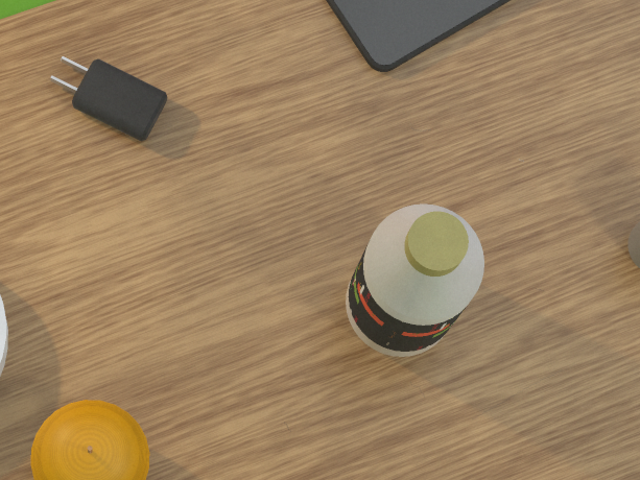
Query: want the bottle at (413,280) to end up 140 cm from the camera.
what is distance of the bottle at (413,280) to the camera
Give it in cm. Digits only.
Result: 107.8
